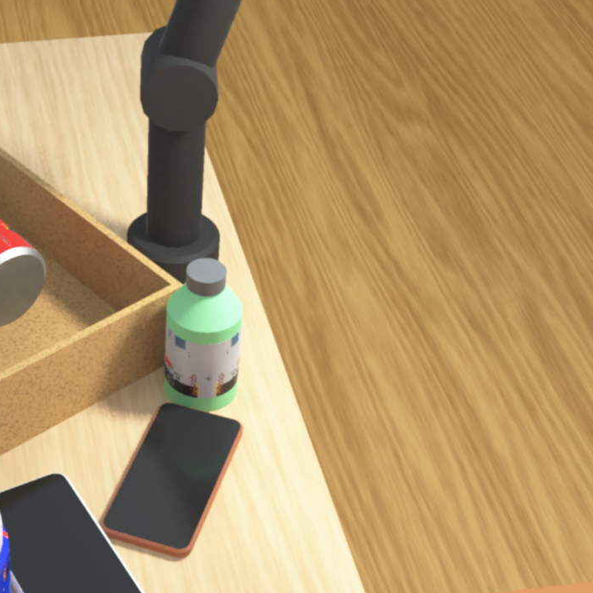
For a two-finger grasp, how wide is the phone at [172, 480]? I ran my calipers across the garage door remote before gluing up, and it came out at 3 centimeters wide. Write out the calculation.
Depth ≈ 109.5 cm
Endpoints: (131, 460), (214, 497)
Apparent size = √((214 - 131)² + (497 - 460)²) = 91 px
Focal length ≈ 1490 px
Actual size = depth × apparent size / focal length = 109.5 × 91 / 1490 = 6.7 cm
